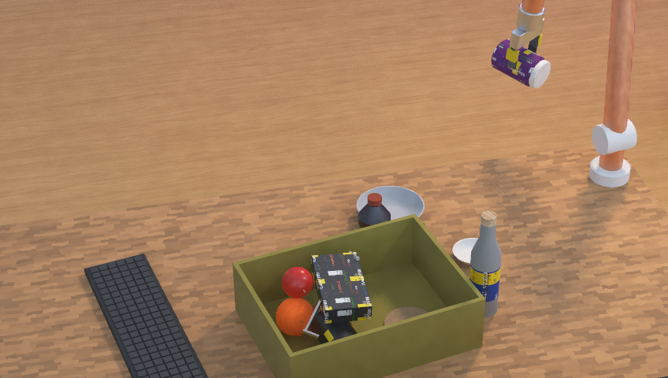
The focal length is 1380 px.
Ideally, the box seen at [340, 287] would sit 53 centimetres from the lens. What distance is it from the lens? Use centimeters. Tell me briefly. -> 267 centimetres.
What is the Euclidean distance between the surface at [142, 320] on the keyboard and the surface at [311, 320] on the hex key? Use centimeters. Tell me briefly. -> That's roughly 36 centimetres.
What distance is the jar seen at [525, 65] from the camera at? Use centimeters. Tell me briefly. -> The jar seen at [525, 65] sits about 339 centimetres away.
